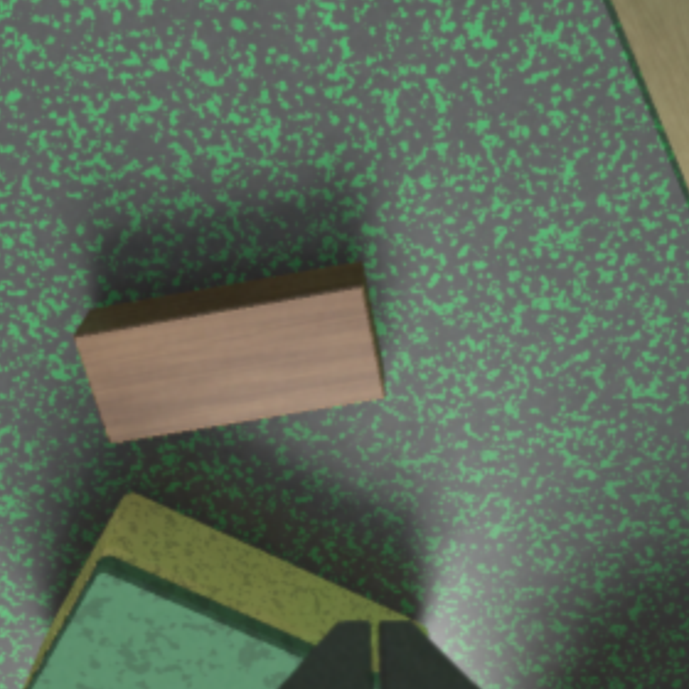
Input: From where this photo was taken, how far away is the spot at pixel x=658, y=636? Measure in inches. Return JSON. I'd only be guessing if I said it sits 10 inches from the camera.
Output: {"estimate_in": 10.2}
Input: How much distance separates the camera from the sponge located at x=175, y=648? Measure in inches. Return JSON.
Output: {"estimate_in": 8.8}
